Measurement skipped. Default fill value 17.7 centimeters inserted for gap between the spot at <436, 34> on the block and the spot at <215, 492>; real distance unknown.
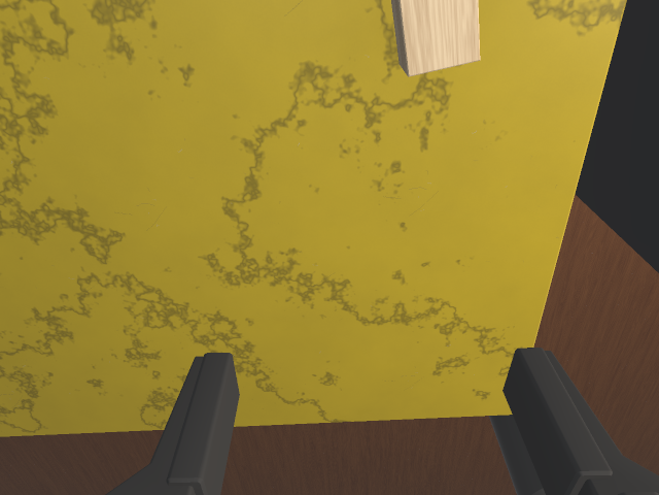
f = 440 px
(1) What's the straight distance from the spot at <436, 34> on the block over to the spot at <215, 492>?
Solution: 19.7 centimeters
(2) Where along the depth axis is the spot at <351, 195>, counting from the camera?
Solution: 27.9 centimeters
